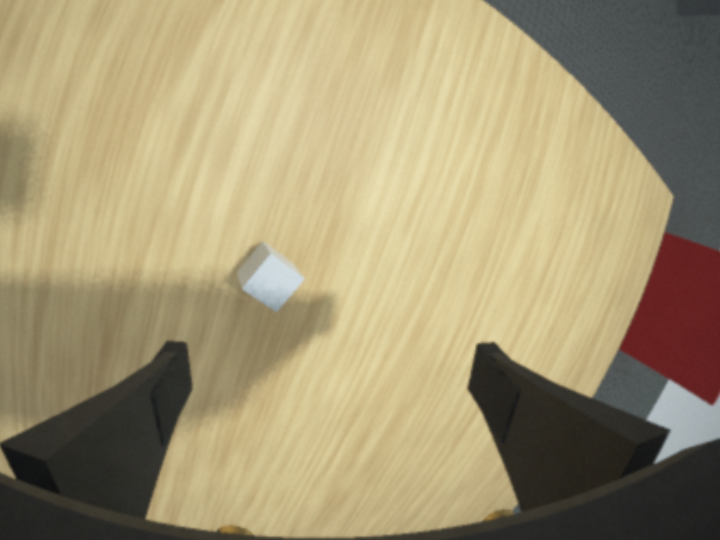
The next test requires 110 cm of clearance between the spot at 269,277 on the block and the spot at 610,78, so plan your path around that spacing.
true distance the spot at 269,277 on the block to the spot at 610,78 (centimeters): 169.3
